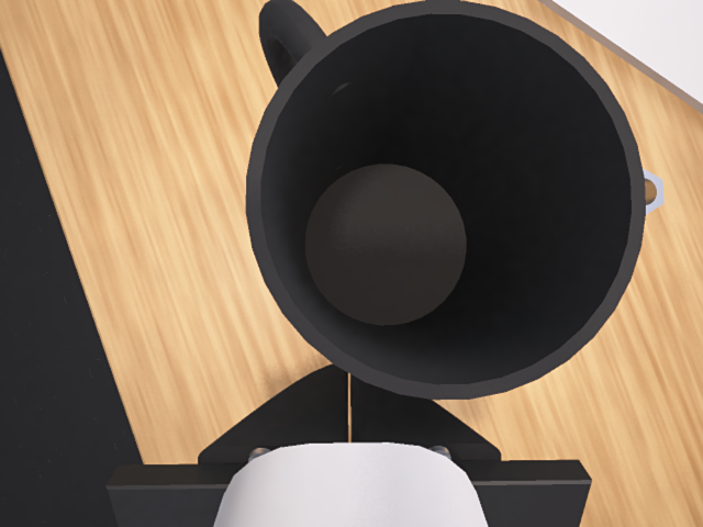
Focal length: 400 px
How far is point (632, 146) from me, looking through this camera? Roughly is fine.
Around 3 inches
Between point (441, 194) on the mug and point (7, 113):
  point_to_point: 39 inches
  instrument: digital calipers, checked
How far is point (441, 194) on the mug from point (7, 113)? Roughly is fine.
39 inches
